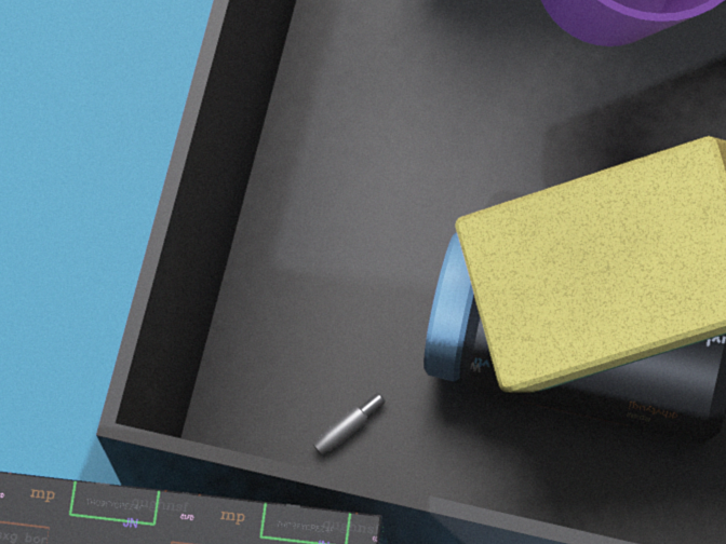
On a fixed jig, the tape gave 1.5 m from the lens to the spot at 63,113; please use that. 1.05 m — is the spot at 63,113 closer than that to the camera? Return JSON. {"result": false}
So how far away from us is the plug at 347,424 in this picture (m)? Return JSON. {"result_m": 1.45}
